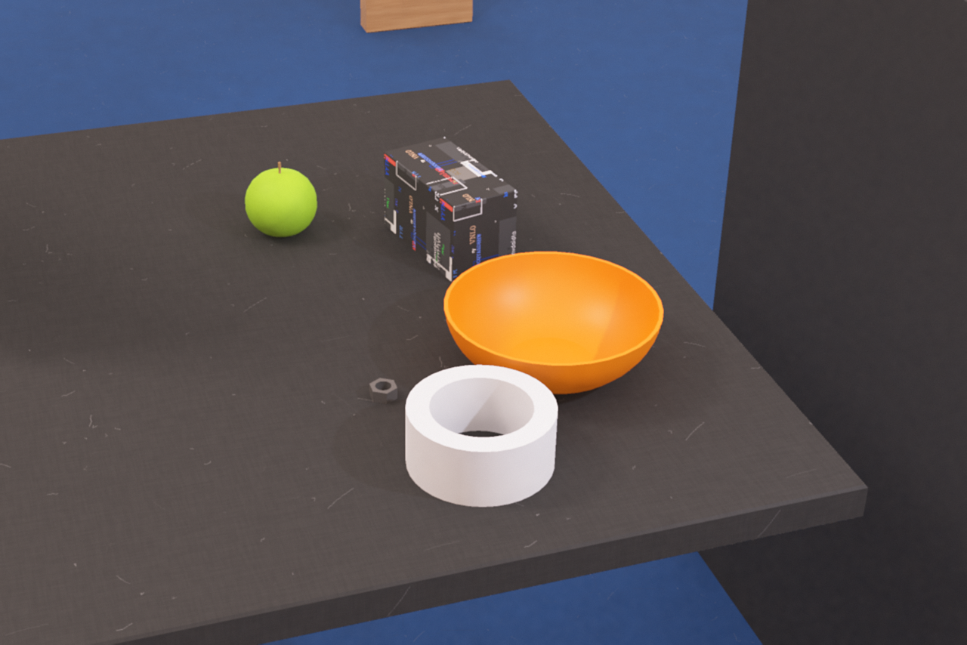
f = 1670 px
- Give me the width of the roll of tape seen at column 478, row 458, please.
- approx. 106 mm
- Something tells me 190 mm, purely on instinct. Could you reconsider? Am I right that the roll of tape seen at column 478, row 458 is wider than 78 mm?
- yes
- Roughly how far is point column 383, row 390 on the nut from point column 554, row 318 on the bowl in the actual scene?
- approx. 175 mm
